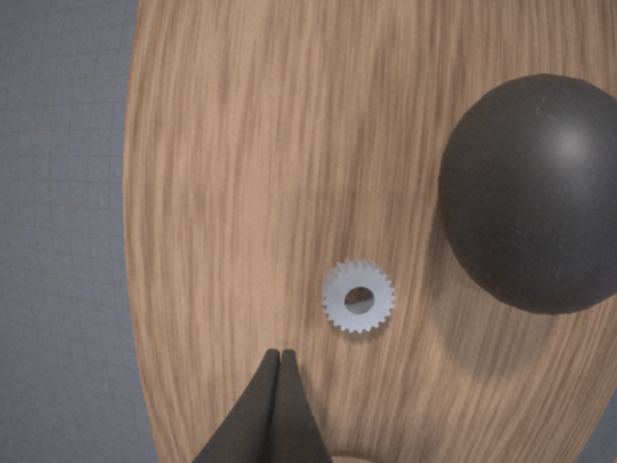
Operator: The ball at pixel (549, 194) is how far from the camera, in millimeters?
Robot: around 62 mm
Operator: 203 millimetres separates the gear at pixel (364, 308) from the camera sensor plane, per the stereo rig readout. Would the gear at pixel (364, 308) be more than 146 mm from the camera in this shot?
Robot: yes
